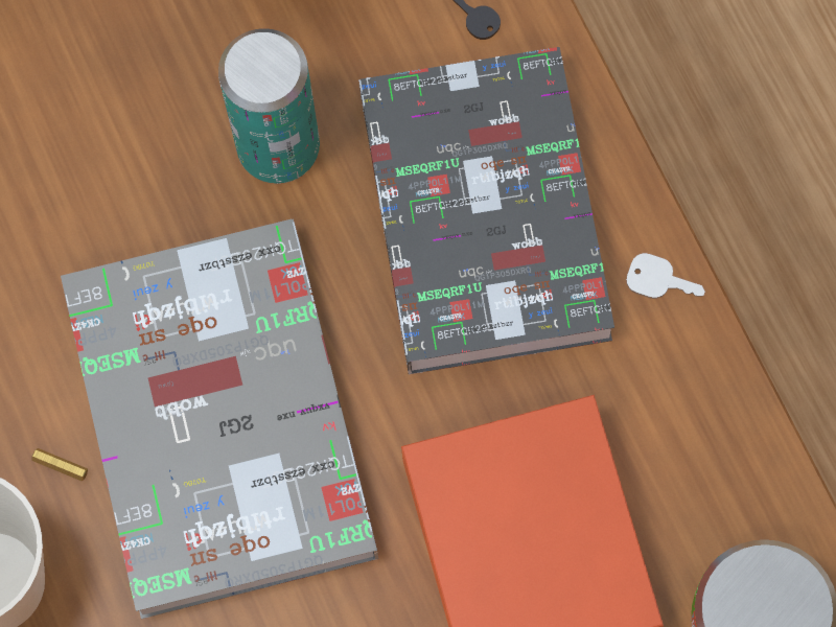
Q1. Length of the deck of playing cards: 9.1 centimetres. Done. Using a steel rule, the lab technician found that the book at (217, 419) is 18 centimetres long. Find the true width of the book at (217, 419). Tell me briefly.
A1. 12 centimetres

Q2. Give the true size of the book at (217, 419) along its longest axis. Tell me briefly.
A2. 18 centimetres.

